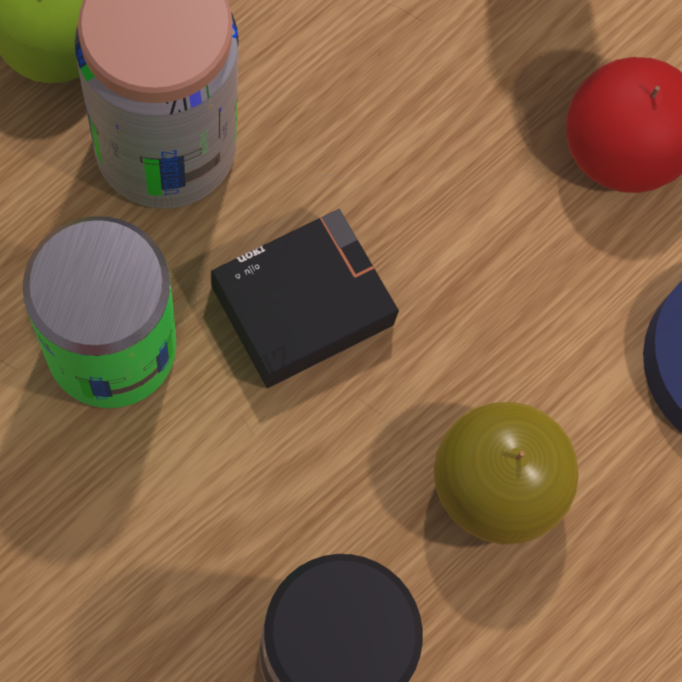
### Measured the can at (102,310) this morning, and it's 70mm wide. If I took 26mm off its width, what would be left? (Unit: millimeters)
Going by the figure you gave, it's 44mm.

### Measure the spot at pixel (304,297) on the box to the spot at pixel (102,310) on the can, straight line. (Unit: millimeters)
The vector from the spot at pixel (304,297) on the box to the spot at pixel (102,310) on the can has a length of 138mm.

